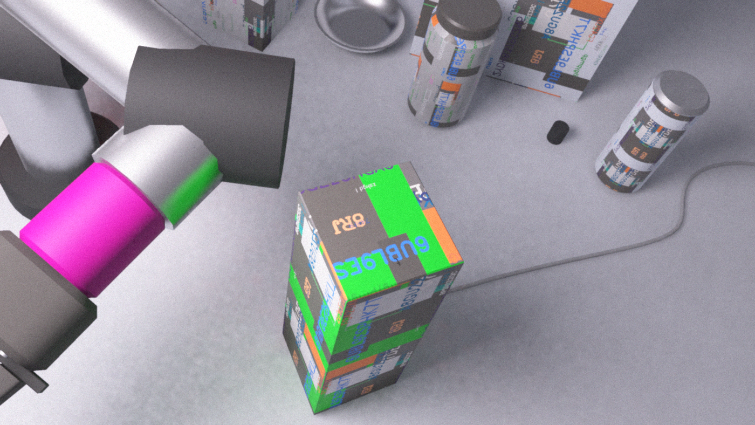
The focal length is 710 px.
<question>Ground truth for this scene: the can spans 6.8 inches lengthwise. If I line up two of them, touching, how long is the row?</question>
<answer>13.6 inches.</answer>
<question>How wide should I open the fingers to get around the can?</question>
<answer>2.6 inches.</answer>
